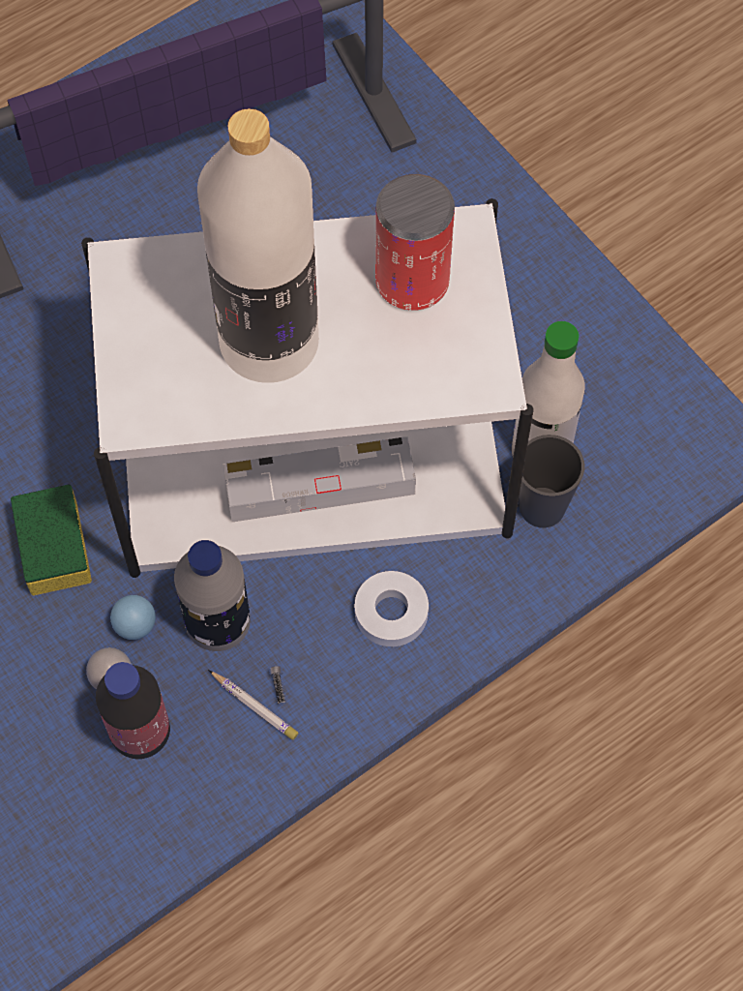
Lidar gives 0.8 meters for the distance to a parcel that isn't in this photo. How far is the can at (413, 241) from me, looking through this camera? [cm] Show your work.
Real size: about 6.5 cm
Endpoints: (375, 242), (452, 242)
Size in pixels = 452 - 375 = 77 px
Focal length: about 1880 px
Distance = focal length * real size / size in pixels = 1880 * 6.5 / 77 = 158.7 cm
